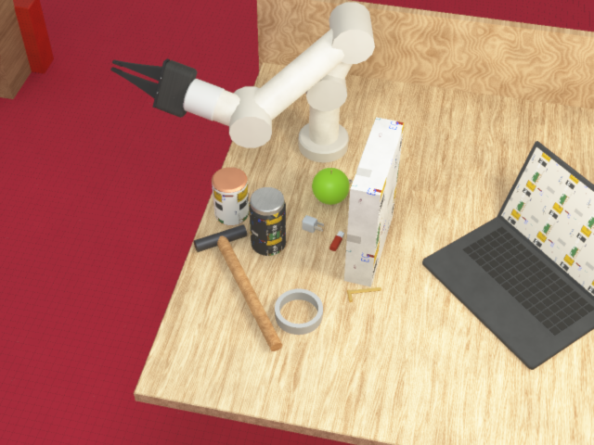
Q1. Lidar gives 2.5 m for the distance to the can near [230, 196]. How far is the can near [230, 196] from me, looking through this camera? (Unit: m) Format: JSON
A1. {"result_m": 2.5}

